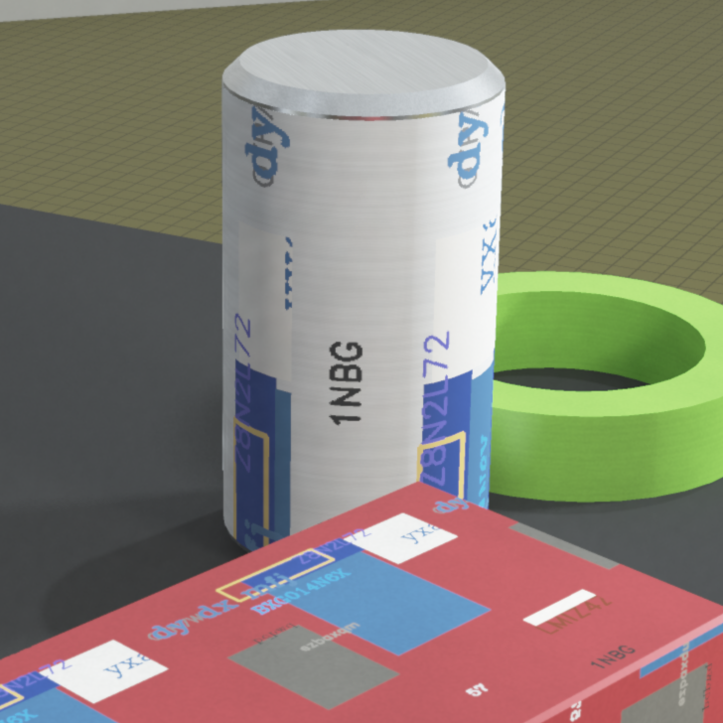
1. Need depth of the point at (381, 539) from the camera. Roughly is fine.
15 in.
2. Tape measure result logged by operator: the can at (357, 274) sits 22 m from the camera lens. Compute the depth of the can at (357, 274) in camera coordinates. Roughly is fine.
That 22 m doesn't fit this picture. I'd estimate 22 in.
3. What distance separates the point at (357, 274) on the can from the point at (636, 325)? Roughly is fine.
7 in.
